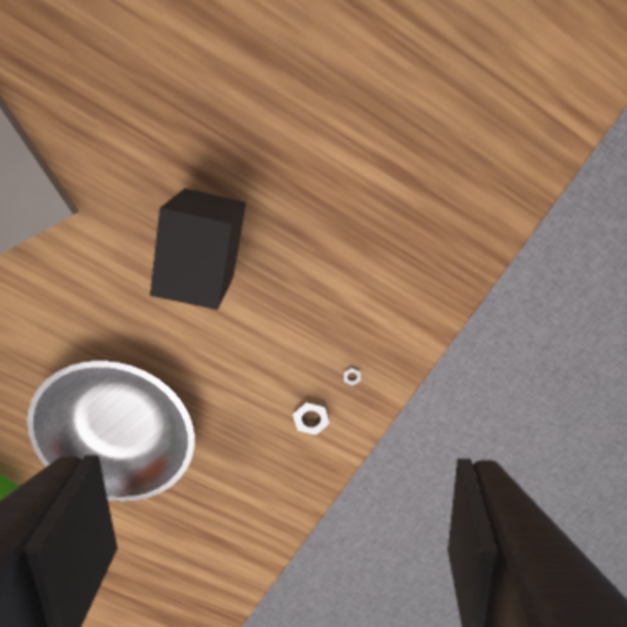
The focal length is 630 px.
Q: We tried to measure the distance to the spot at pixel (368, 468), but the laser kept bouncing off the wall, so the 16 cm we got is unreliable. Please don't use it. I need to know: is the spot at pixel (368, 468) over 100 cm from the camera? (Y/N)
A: Y.
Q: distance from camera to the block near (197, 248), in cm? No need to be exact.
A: 30 cm.
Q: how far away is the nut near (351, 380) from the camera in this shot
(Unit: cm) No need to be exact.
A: 37 cm.
